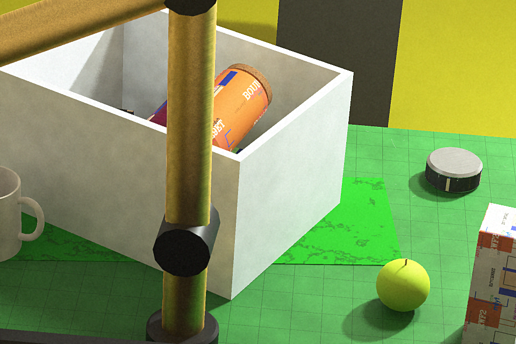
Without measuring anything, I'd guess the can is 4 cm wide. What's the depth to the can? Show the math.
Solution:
Actual span ≈ 8.4 cm
Endpoints: (425, 166), (481, 174)
Apparent span = √((481 − 425)² + (174 − 166)²) = 57 px
Focal length ≈ 1670 px
Distance from the camera = focal length × actual span / apparent span = 1670 × 8.4 / 57 = 246.1 cm
